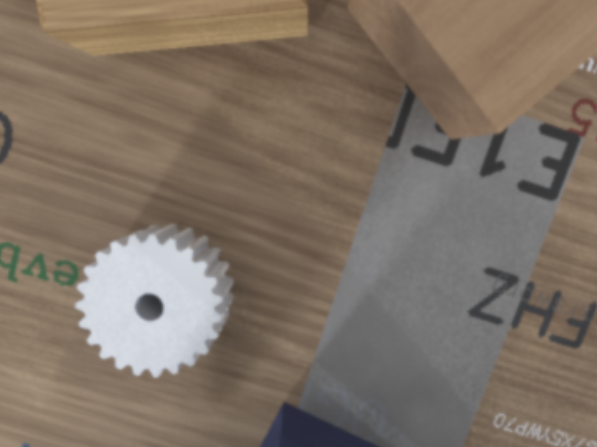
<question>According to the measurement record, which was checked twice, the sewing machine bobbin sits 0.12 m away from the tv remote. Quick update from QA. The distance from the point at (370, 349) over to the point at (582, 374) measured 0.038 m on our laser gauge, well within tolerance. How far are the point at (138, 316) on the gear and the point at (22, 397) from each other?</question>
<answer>0.035 m</answer>
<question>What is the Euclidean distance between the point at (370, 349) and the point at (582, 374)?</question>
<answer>0.038 m</answer>
